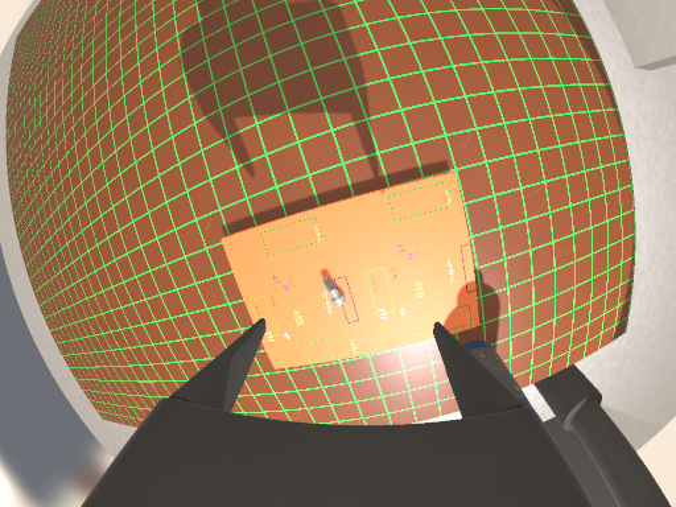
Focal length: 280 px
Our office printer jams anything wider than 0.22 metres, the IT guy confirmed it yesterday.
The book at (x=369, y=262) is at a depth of 0.25 metres.
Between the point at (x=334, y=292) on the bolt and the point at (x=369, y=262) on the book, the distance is 0.04 metres.
